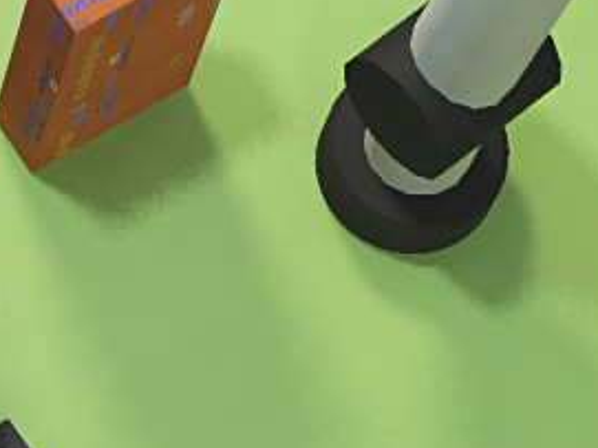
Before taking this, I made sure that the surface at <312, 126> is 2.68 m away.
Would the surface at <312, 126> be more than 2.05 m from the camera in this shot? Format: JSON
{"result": true}
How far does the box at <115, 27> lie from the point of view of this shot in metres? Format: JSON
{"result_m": 2.51}
